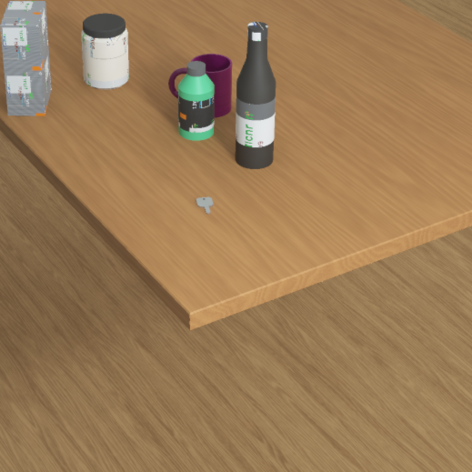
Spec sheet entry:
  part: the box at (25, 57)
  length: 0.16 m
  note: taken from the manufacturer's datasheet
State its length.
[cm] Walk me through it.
Physical size ~ 16.0 cm (from the question)
There's nothing to calculate: the length is 16.0 cm.
